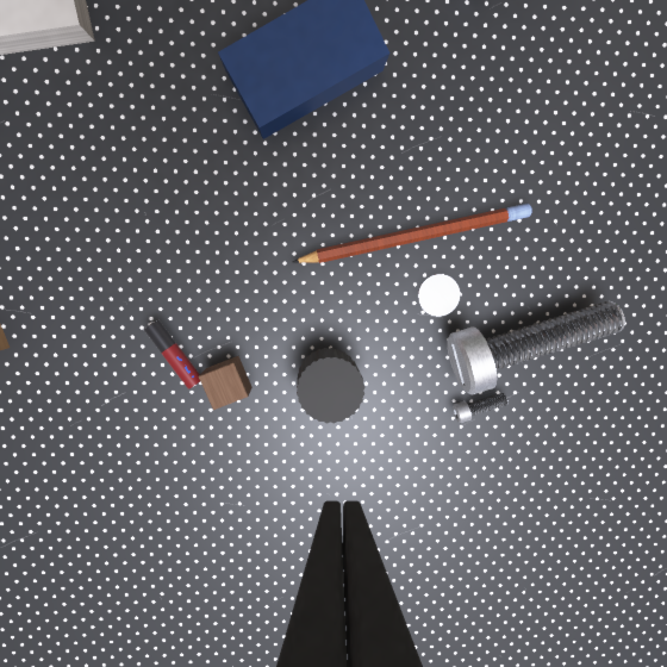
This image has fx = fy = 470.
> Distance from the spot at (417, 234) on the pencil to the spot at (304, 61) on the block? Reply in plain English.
It's about 11 cm.
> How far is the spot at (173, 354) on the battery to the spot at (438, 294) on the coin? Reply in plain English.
They're about 16.3 cm apart.
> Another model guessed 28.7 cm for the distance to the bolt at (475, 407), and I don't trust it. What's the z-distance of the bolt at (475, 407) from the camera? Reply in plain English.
Roughly 29 cm.
